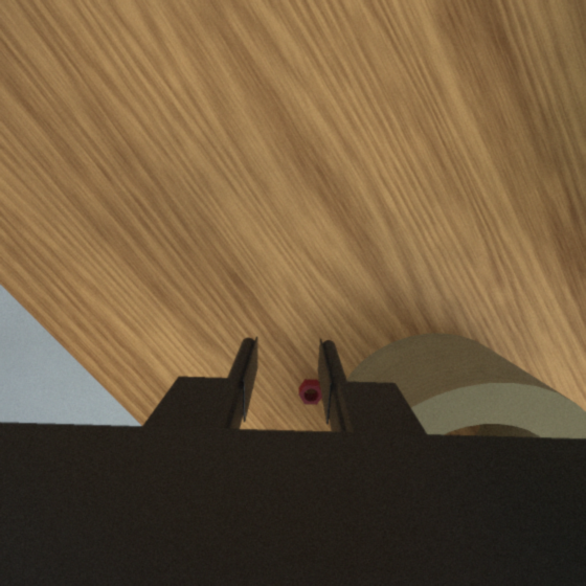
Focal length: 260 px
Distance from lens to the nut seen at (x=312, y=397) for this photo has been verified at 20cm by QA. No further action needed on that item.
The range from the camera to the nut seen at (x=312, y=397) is 20cm.
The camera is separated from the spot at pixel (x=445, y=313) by 19cm.
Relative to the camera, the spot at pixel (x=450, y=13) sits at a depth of 14cm.
